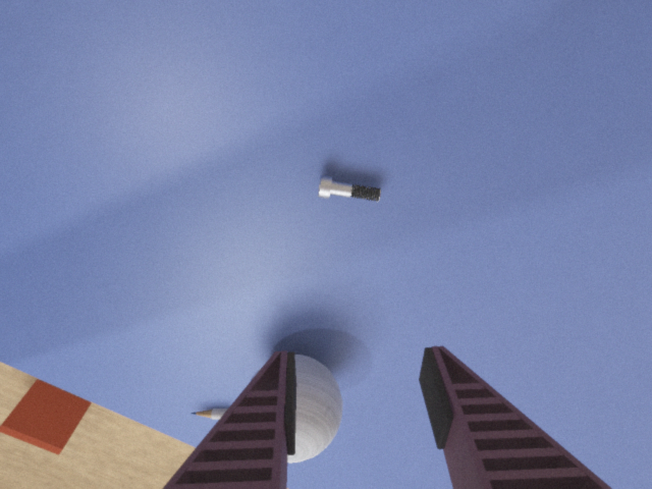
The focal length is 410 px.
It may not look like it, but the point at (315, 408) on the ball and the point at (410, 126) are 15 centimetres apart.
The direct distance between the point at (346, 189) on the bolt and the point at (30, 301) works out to 20.8 centimetres.
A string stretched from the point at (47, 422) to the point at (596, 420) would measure 183.3 centimetres.
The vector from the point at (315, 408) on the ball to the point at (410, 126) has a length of 15 centimetres.
